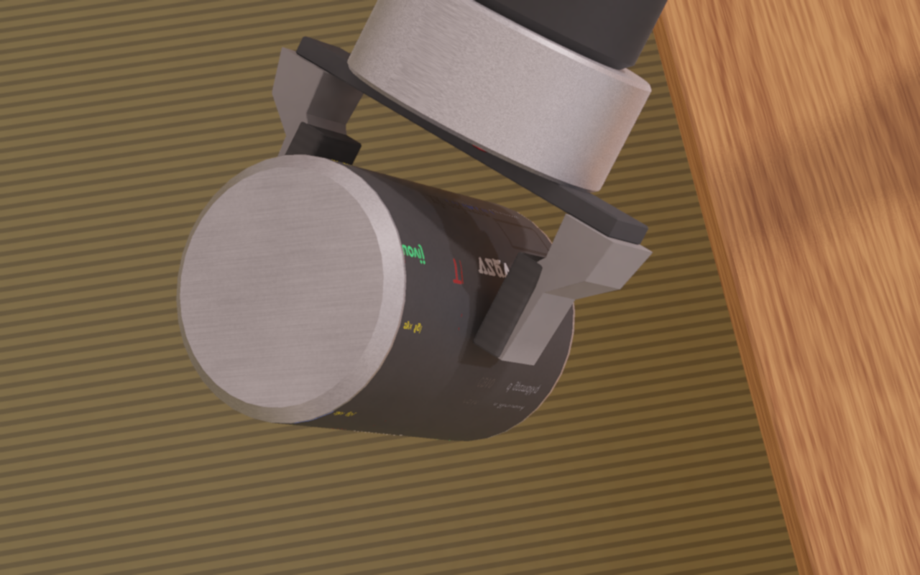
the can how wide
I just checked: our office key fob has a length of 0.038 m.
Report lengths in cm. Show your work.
Depth ≈ 74.6 cm
Opposite edges: (344, 429), (406, 180)
Size in the image = √((406 - 344)² + (429 - 180)²) = 257 px
Focal length ≈ 2670 px
True size = depth × size in the image / focal length = 74.6 × 257 / 2670 = 7.2 cm
